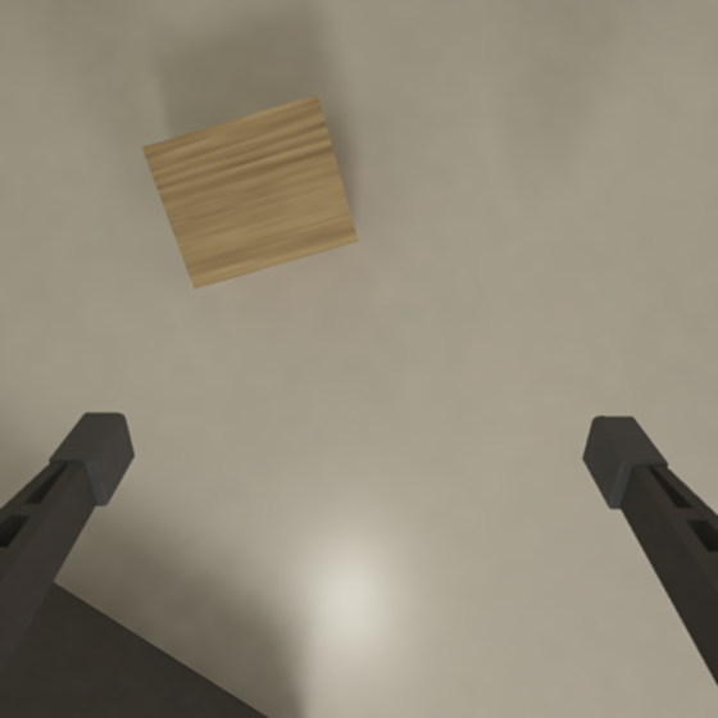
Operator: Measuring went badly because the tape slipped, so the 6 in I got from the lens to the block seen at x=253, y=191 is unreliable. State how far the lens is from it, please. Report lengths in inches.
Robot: 5.5 in
